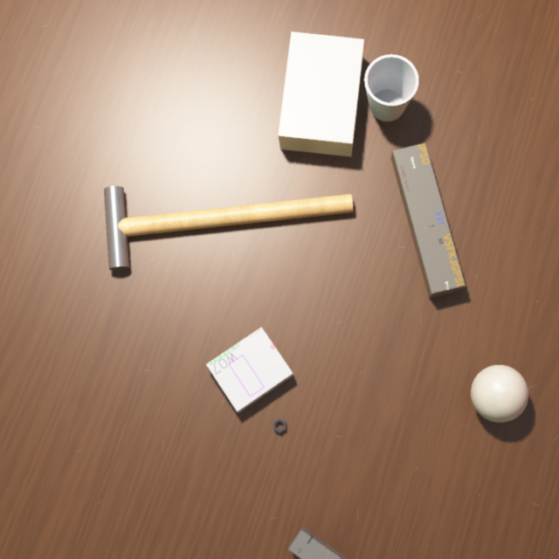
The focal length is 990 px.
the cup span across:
7 centimeters
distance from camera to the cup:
137 centimeters
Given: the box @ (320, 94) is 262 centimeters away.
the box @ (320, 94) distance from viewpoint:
262 centimeters
